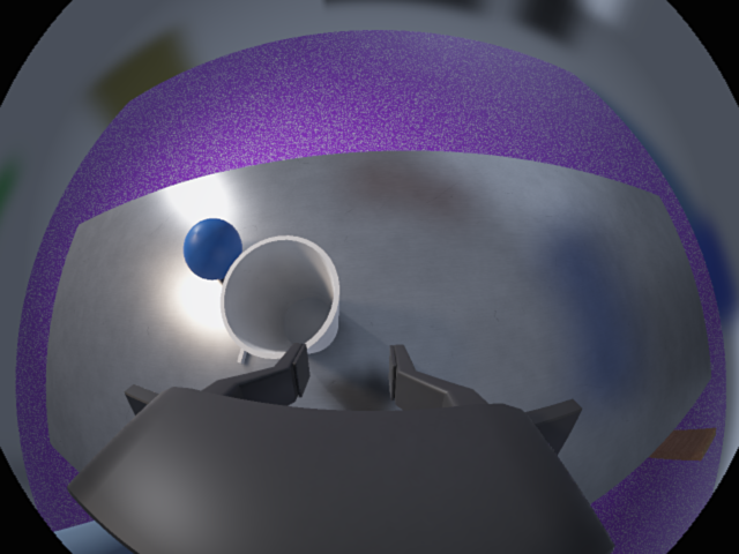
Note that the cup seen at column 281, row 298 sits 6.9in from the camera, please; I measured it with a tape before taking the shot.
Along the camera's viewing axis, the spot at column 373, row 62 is 63.9in out.
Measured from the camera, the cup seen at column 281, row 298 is 6.9in away.
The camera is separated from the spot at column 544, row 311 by 7.5in.
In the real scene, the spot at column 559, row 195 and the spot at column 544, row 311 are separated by 6.5in, point to point.
